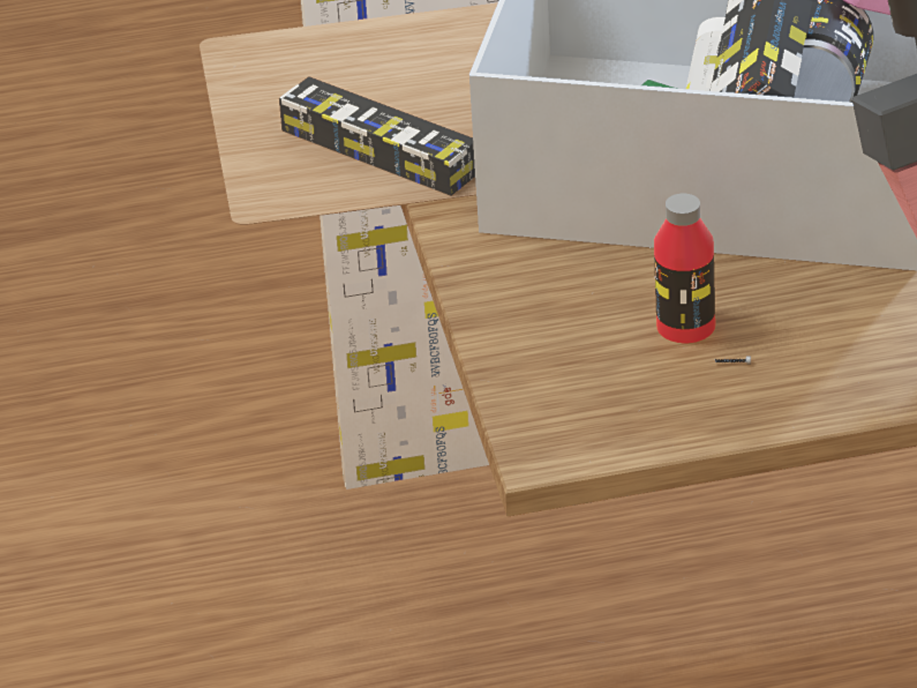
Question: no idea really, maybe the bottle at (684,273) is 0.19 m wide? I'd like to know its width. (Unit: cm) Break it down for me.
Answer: Depth ≈ 363.9 cm
Opposite edges: (655, 269), (713, 267)
Span in the image = √((713 - 655)² + (269 - 267)²) = 58 px
Focal length ≈ 4210 px
Physical span = depth · span in the image / focal length = 363.9 · 58 / 4210 = 5.0 cm
